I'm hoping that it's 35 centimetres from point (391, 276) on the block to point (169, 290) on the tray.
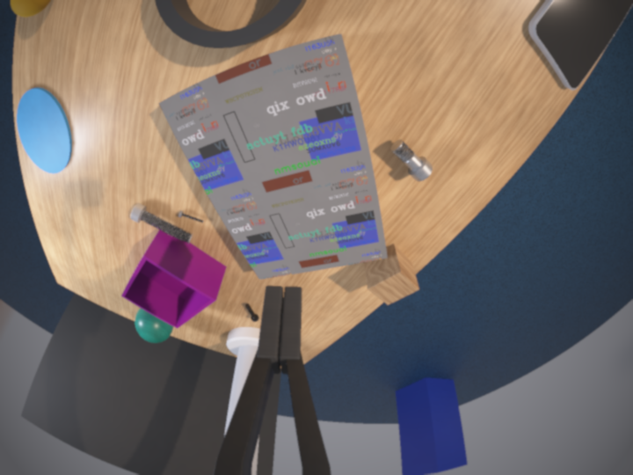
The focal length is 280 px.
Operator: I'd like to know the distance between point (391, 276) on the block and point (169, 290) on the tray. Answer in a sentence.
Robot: The straight-line distance between point (391, 276) on the block and point (169, 290) on the tray is 28.4 centimetres.
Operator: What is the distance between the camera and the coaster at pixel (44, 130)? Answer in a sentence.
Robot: The coaster at pixel (44, 130) is at a depth of 16.9 centimetres.
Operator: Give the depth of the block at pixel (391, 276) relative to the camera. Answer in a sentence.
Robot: Measured from the camera, the block at pixel (391, 276) is 24.4 centimetres away.
